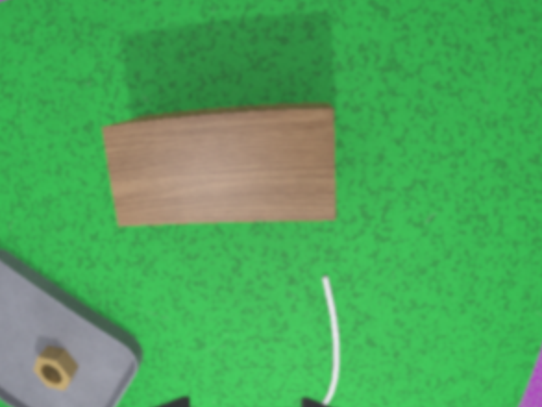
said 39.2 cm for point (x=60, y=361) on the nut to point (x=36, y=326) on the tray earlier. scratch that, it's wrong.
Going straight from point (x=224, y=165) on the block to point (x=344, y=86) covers 10.2 cm.
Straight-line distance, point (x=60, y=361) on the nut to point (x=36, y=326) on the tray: 4.4 cm.
